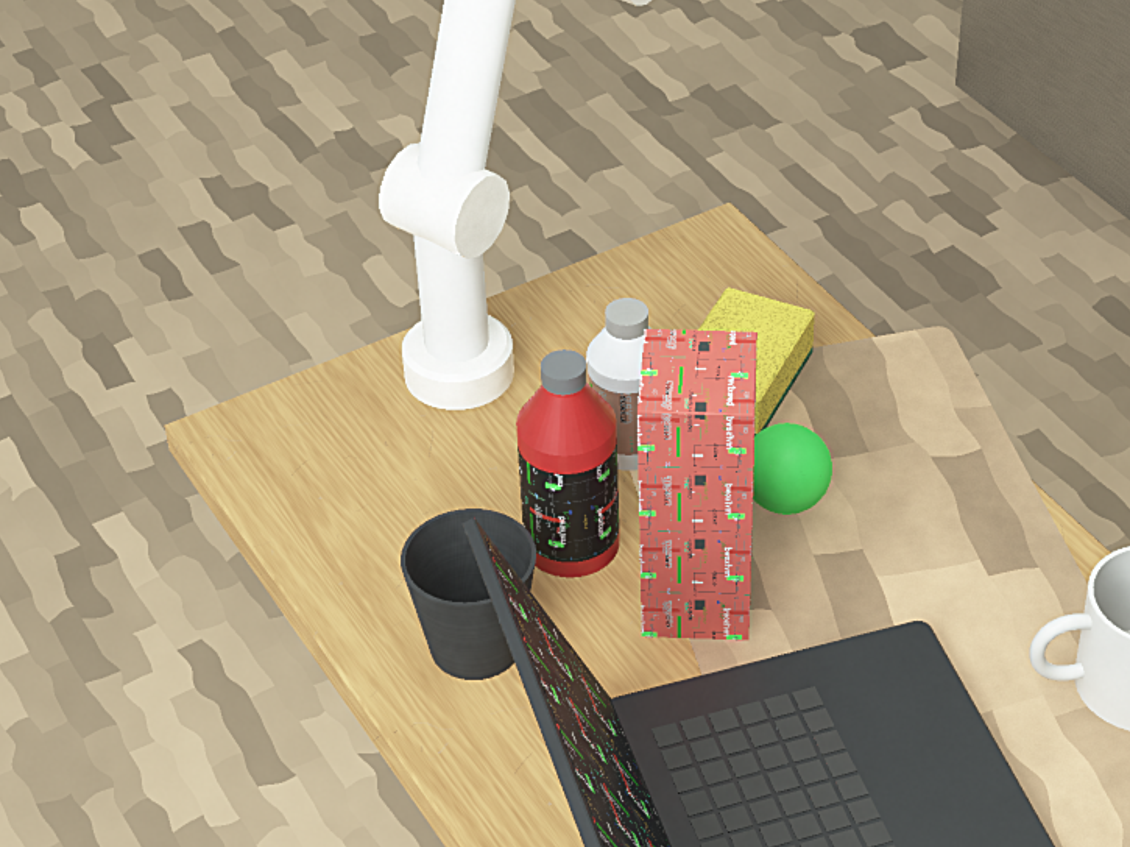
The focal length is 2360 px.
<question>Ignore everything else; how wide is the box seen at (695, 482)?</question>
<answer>0.07 m or so.</answer>
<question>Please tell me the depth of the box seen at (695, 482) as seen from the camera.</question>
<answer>Its depth is about 1.48 m.</answer>
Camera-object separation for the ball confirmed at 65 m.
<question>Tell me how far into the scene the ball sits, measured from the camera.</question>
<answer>I think there's been a mix-up: it looks like 1.61 m, not 65 m.</answer>
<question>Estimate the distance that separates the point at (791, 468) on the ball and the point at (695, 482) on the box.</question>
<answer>It's about 0.16 m.</answer>
